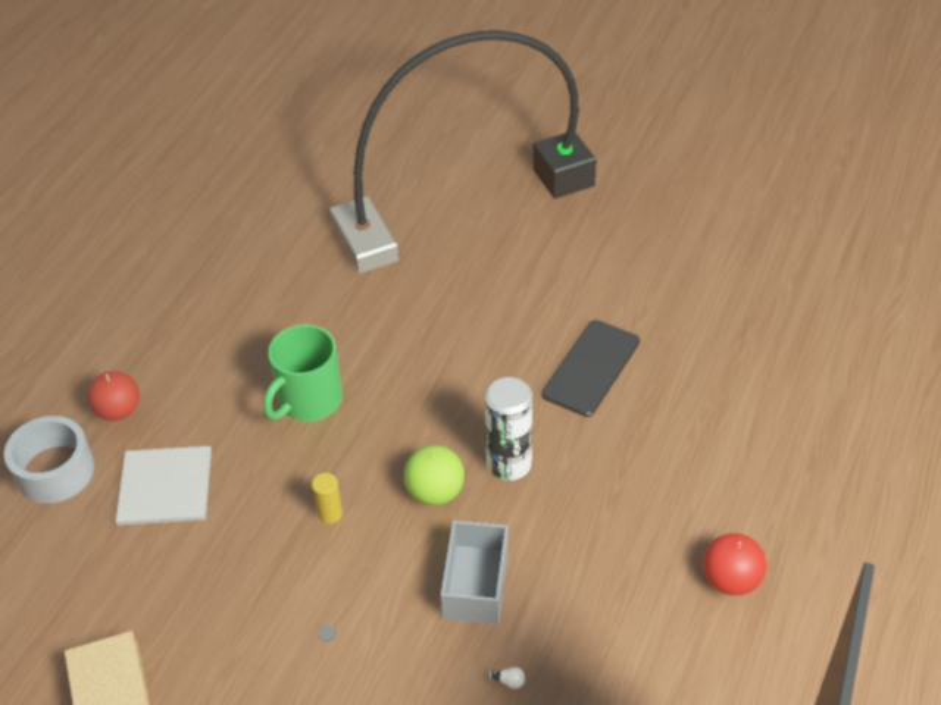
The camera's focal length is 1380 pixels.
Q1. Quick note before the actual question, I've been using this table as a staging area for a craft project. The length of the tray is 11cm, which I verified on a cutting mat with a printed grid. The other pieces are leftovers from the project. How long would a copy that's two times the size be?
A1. 22cm.

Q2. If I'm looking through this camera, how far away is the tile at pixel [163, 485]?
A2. 163cm.

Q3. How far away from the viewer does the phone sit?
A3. 173cm.

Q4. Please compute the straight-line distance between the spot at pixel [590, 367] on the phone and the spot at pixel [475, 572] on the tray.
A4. 33cm.

